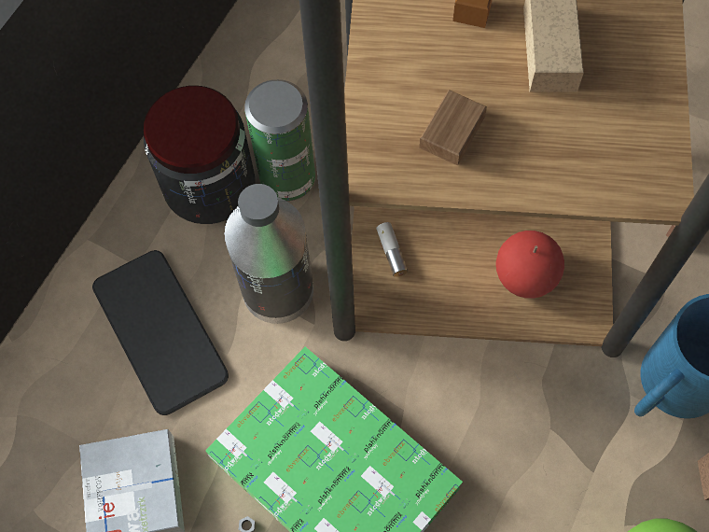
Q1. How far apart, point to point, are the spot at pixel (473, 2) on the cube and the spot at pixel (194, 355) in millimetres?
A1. Around 398 mm.

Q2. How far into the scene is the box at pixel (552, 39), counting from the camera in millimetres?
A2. Around 718 mm.

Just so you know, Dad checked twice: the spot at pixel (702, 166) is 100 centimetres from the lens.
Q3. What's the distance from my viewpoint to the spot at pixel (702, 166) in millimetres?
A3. 1000 mm.

